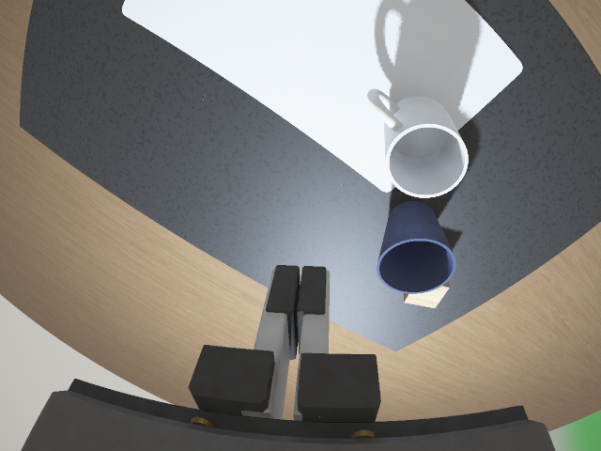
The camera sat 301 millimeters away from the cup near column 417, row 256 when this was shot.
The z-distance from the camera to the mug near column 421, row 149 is 255 millimeters.
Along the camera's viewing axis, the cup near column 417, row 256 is 301 millimeters out.
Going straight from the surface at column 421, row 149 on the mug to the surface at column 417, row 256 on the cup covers 105 millimeters.
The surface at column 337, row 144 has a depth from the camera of 271 millimeters.
